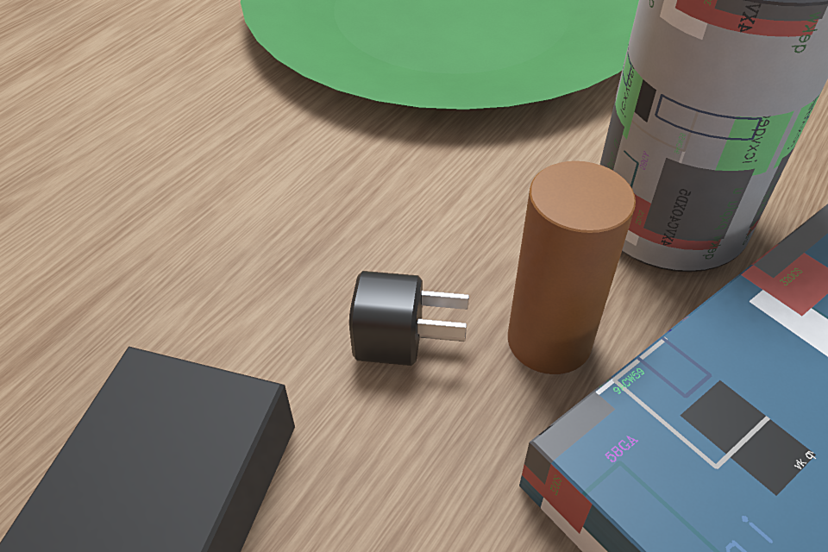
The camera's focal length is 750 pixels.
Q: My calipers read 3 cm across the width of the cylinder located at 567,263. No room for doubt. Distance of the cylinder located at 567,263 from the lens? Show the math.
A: Real span ~ 3.0 cm (as stated)
Edges: (520, 253), (612, 281)
Span in the image = sqrt((612 - 520)**2 + (281 - 253)**2) = 96 px
Distance = focal length * real span / span in the image = 750 * 3.0 / 96 = 23.4 cm
